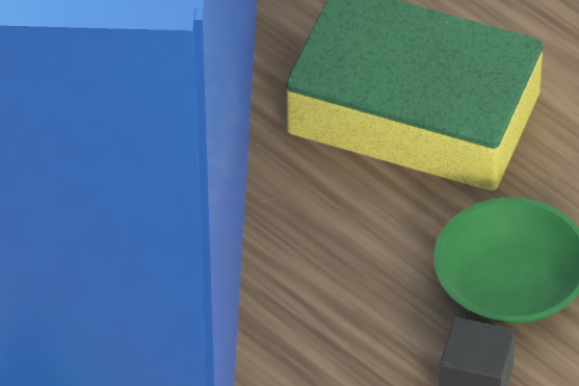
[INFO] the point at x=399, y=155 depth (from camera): 7 feet.
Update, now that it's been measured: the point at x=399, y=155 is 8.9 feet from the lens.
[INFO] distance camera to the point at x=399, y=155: 8.9 feet.
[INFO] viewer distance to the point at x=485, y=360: 8.4 feet.
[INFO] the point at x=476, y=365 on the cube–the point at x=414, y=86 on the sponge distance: 0.7 feet.
